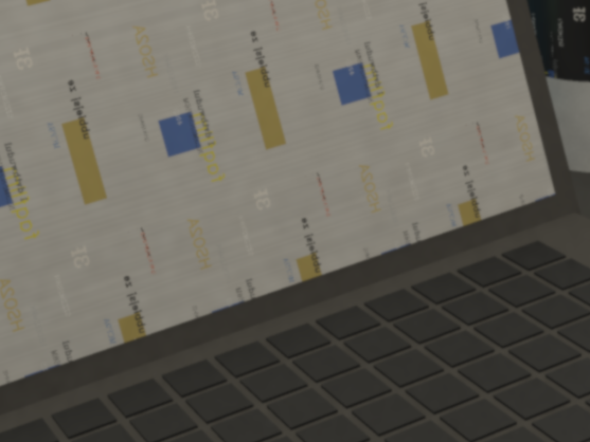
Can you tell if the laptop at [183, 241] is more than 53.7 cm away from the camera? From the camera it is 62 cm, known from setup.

Yes

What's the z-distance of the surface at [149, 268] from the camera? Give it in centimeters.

61.4 cm

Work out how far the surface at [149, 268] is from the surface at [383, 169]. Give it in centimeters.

11.9 cm

